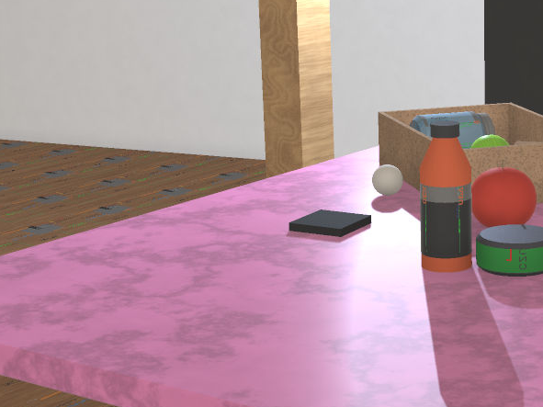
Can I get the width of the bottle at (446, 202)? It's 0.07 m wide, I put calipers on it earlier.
0.07 m wide.

